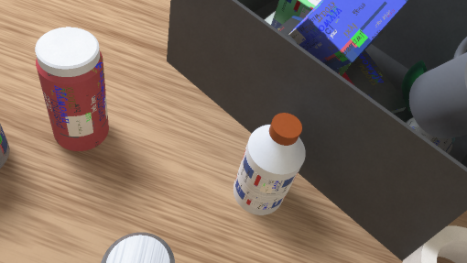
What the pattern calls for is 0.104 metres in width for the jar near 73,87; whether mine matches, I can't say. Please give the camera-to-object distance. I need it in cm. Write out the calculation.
Physical size ≈ 5.9 cm
Edge pixels: (44, 96), (104, 81)
Size in pixels = sqrt((104 - 44)^2 + (96 - 81)^2) = 62 px
Focal length ≈ 440 px
Depth = focal length * physical size / size in pixels = 440 * 5.9 / 62 = 41.9 cm
